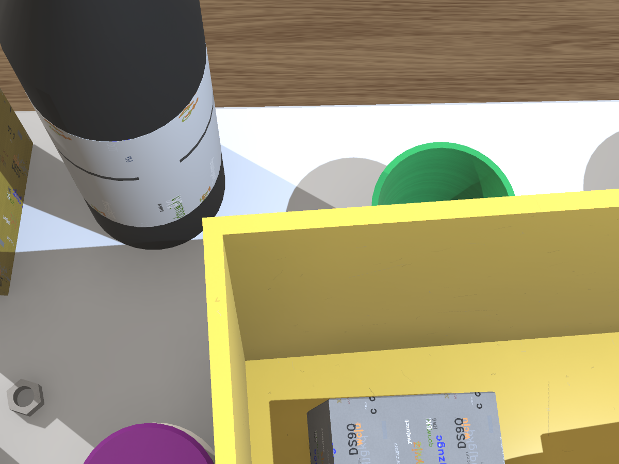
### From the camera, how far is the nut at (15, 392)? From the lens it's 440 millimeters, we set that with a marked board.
440 millimeters

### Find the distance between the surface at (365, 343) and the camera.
434 millimeters

